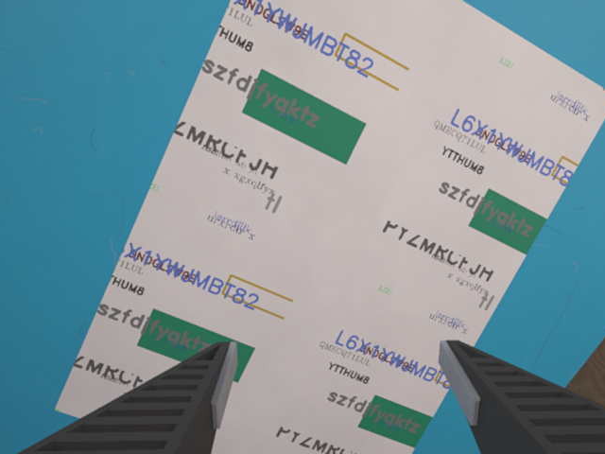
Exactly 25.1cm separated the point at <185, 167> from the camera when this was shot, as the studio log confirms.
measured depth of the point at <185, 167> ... 25.1cm
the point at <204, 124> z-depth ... 24.7cm
